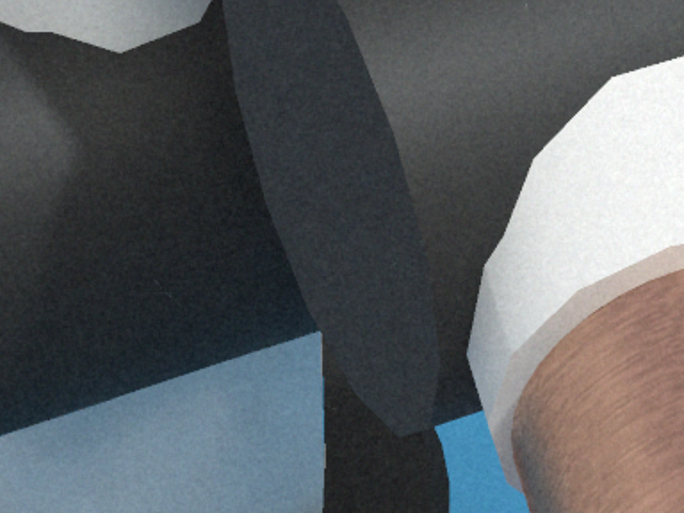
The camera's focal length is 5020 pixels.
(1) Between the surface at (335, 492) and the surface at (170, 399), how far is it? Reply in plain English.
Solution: Between the surface at (170, 399) and the surface at (335, 492), the distance is 82 mm.
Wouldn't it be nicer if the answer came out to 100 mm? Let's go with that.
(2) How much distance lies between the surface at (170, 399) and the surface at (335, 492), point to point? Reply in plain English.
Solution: The distance from the surface at (170, 399) to the surface at (335, 492) is 82 mm.
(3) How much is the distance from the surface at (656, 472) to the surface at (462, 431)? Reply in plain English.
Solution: From the surface at (656, 472) to the surface at (462, 431) it is 340 mm.
